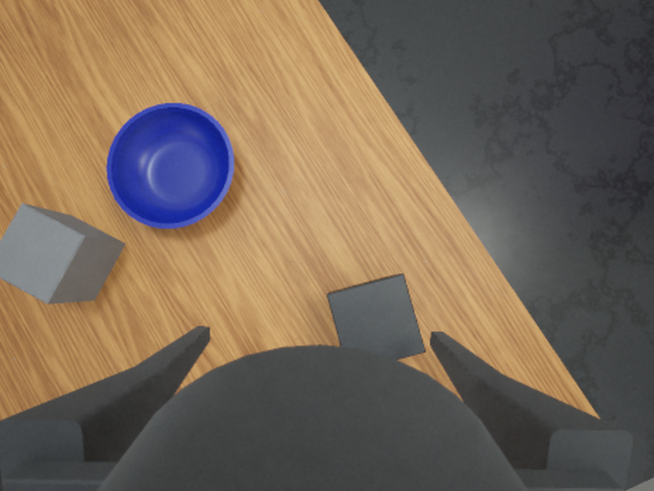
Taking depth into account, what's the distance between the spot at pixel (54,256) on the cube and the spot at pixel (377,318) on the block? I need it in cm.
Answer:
17.8
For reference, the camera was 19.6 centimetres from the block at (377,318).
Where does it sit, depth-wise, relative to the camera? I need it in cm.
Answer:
19.6
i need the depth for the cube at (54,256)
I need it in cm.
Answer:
20.5
